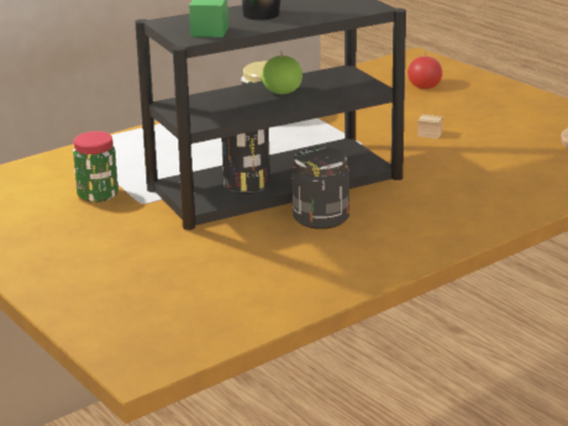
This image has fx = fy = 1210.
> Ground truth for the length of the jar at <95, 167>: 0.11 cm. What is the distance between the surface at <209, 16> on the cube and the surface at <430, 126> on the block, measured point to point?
0.54 meters
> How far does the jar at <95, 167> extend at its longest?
About 0.11 meters, going by the photo. Is 0.11 cm a typo?
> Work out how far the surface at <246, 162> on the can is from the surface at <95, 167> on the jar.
0.23 meters
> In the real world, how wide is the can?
0.07 meters
